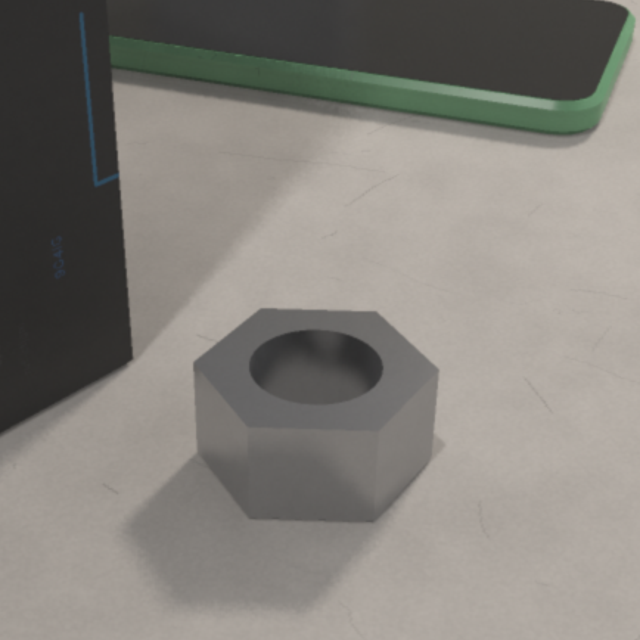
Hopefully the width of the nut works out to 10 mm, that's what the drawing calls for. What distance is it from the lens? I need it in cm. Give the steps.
Physical size ≈ 3.6 cm
Endpoints: (195, 411), (434, 418)
Size in the image = √((434 − 195)² + (418 − 411)²) = 239 px
Focal length ≈ 1370 px
Depth = focal length × physical size ÷ size in the image = 1370 × 3.6 ÷ 239 = 20.6 cm
